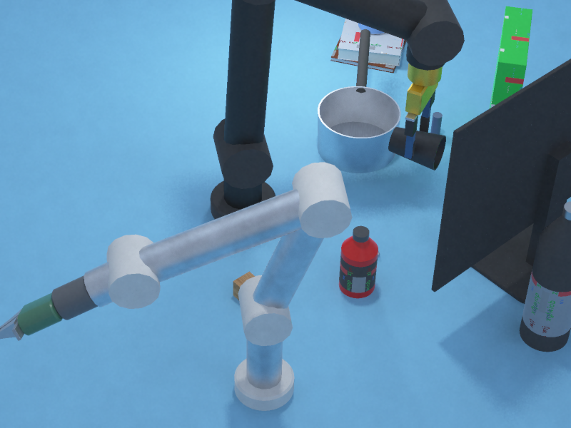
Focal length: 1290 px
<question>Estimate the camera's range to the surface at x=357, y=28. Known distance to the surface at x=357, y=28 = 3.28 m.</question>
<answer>3.28 m from the camera.</answer>
